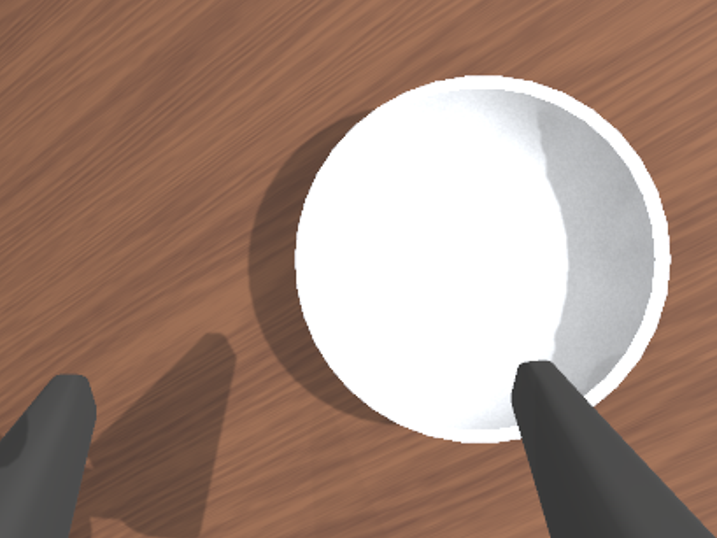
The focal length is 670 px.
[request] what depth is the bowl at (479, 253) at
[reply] 18.4 centimeters
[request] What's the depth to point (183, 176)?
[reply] 21.6 centimeters
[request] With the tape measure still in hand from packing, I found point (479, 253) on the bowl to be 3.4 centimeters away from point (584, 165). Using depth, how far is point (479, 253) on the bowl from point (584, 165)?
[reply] 3.4 centimeters
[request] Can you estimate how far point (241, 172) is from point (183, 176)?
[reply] 2.1 centimeters
